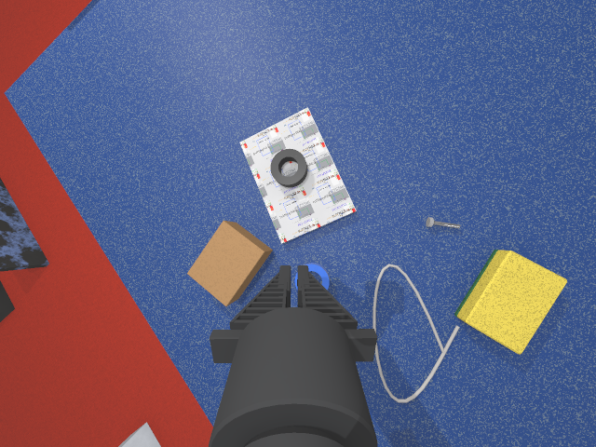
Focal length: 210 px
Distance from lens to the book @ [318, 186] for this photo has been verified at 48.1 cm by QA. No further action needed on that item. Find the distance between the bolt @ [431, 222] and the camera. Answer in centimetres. roughly 43.7 centimetres
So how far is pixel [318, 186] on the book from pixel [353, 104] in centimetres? roughly 21.1 centimetres
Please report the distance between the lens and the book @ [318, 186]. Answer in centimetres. 48.1 centimetres
